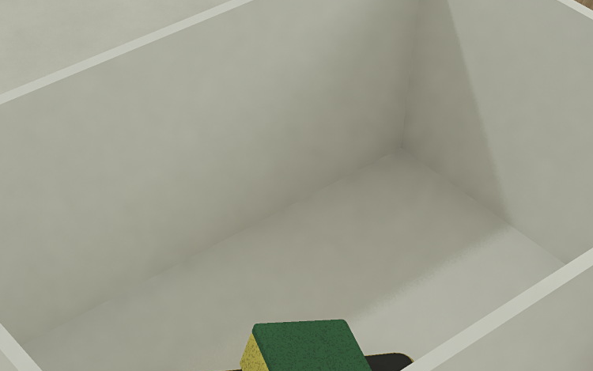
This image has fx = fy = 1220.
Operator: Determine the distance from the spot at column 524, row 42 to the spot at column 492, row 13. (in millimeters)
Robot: 27 mm
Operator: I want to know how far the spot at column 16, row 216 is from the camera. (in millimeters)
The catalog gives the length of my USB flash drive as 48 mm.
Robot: 642 mm
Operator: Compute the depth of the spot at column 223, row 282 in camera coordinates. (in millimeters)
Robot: 743 mm
